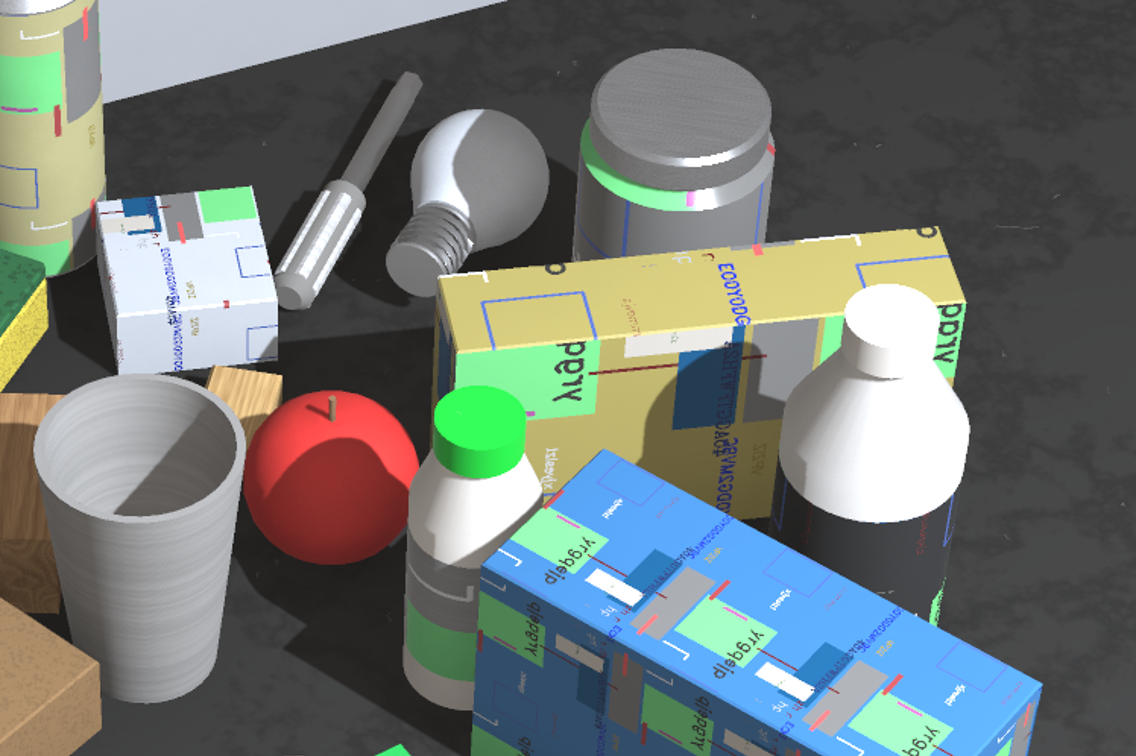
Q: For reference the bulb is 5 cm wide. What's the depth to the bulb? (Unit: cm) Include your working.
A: Physical span = 5.0 cm (your figure)
Opposite edges: (419, 145), (492, 247)
Apparent span = sqrt((492 - 419)**2 + (247 - 145)**2) = 125 px
Focal length ~ 4250 px
Distance = focal length * physical span / apparent span = 4250 * 5.0 / 125 = 170.0 cm
